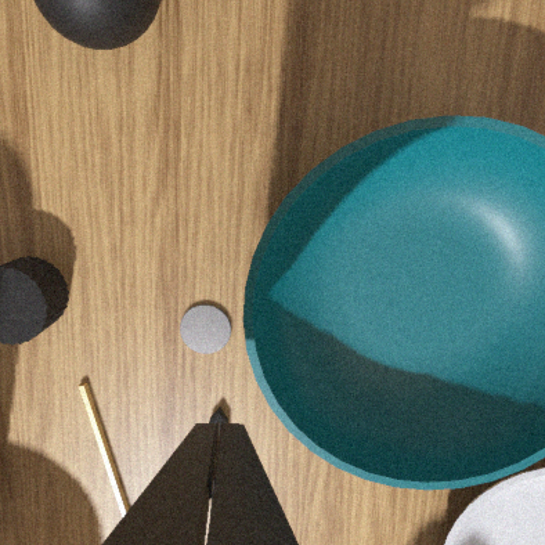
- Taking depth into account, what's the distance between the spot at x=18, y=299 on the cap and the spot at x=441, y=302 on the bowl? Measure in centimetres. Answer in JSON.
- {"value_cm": 15.3}
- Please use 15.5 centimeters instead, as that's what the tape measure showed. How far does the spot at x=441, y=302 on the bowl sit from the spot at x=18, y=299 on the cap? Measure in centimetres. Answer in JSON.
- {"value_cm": 15.5}
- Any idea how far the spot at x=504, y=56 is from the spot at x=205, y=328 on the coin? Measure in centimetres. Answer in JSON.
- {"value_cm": 14.4}
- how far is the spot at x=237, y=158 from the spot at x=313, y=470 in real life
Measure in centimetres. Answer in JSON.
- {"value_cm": 13.2}
